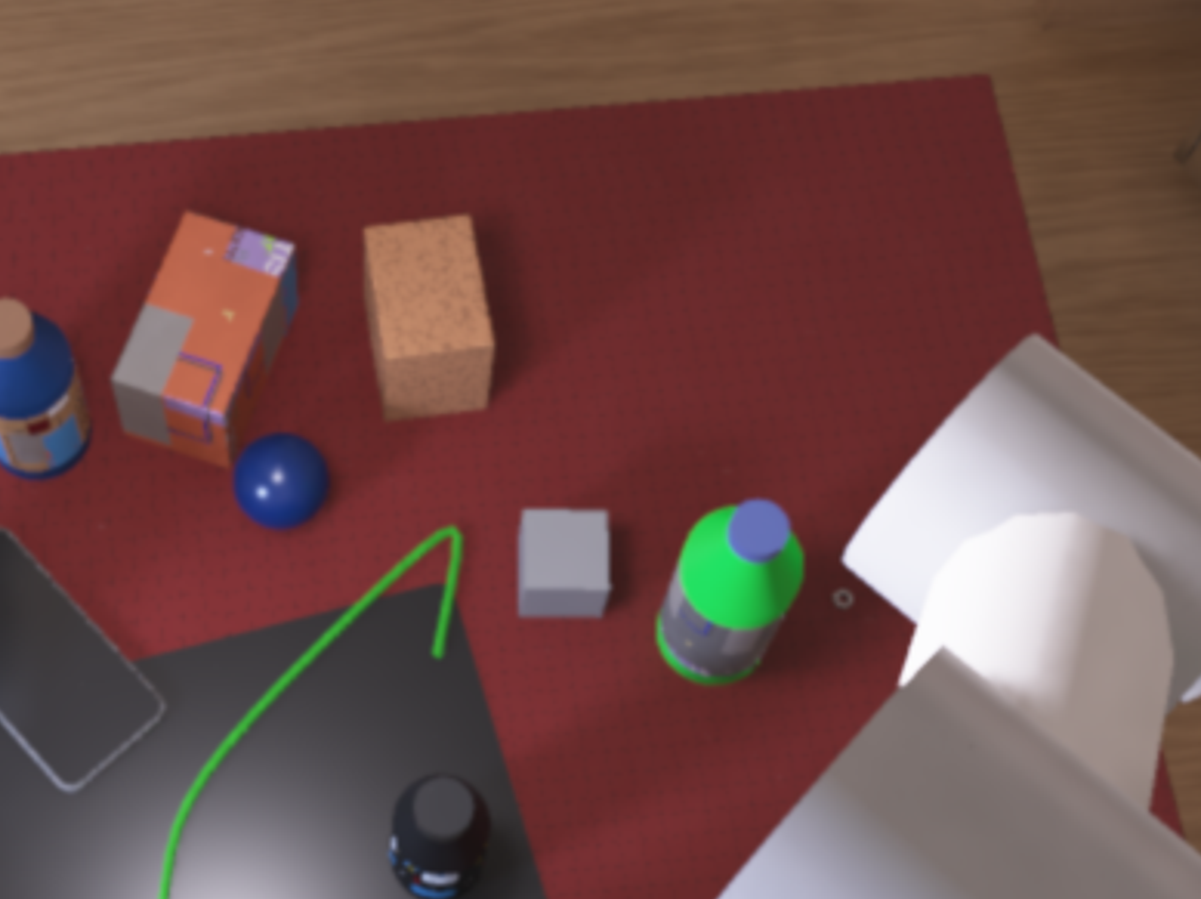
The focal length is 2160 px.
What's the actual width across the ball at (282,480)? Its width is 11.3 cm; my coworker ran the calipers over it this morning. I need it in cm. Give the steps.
Actual span ≈ 11.3 cm (your figure)
There's nothing to calculate: the width is 11.3 cm.
